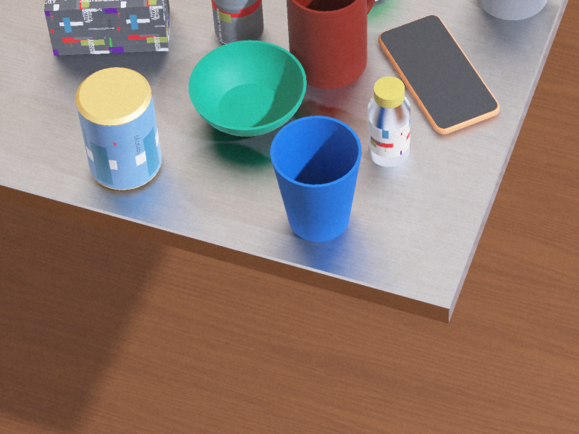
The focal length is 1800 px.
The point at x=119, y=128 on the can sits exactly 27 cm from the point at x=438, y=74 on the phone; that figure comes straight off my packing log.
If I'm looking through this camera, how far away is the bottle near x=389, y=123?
133 cm

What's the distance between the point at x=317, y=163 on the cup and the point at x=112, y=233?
66 cm

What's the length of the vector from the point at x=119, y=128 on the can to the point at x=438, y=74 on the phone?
27 cm

